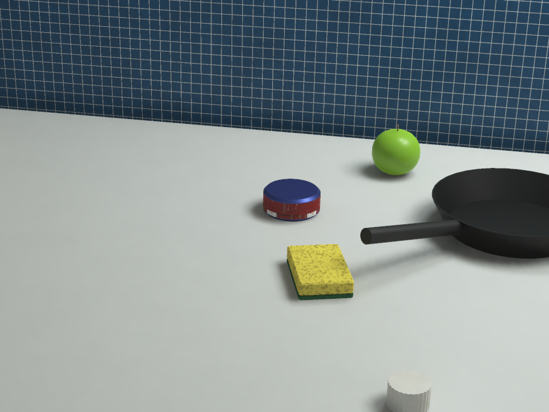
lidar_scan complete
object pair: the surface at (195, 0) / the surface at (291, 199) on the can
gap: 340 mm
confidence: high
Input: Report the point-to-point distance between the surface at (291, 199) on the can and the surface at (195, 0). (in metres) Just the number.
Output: 0.34
